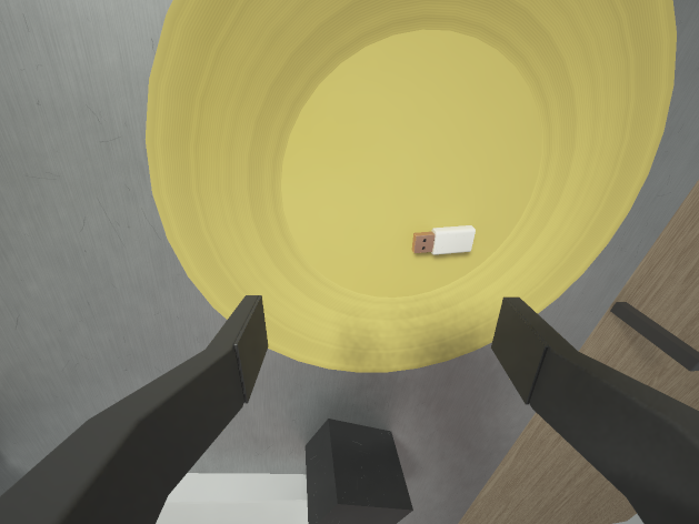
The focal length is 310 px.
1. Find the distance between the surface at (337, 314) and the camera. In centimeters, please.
It's about 20.6 centimetres away.
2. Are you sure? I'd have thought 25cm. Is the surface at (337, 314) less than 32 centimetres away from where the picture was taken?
yep
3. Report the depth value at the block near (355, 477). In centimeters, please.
Roughly 24.9 centimetres from the viewpoint.
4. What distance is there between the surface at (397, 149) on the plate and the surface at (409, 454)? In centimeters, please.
Close to 32.3 centimetres.
